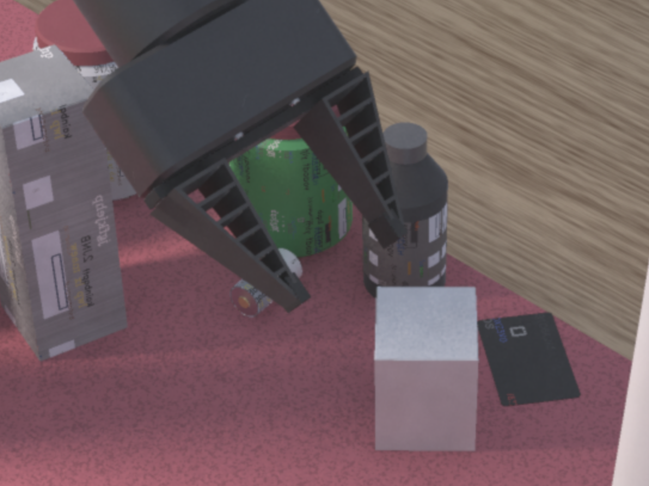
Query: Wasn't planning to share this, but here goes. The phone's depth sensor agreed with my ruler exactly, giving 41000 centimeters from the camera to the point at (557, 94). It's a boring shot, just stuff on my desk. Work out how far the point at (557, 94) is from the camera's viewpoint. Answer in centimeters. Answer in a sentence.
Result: It looks closer to 258.2 centimeters, so I'd double-check that 41000 centimeters.
